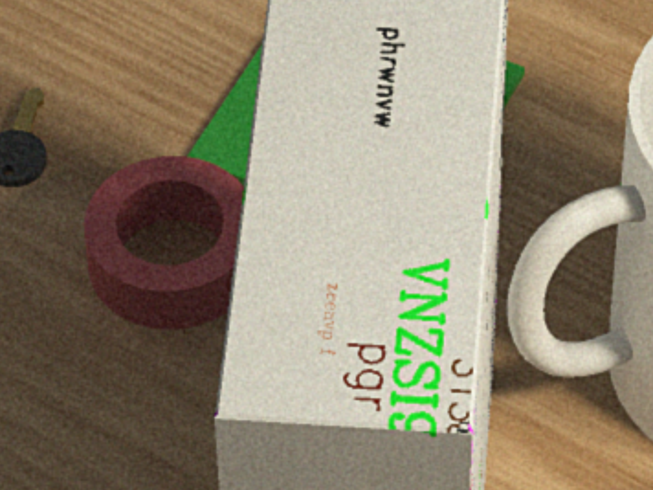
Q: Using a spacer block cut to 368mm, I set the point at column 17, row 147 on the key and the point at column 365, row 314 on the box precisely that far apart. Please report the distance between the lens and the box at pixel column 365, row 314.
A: The depth is 983mm.
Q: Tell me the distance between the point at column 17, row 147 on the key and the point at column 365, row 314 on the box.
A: 368mm, as you mentioned.
